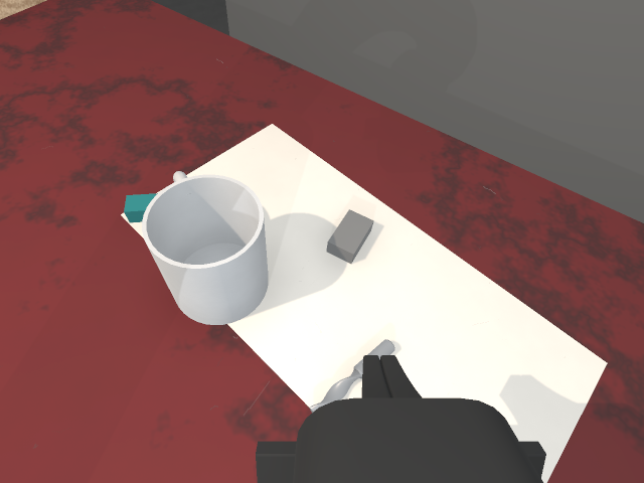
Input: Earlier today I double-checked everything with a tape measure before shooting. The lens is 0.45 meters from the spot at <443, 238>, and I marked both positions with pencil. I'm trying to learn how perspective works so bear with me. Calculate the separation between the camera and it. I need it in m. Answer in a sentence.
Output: You said it's 0.45 meters.
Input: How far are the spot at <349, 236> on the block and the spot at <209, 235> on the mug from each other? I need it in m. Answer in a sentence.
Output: It comes to 0.142 meters.
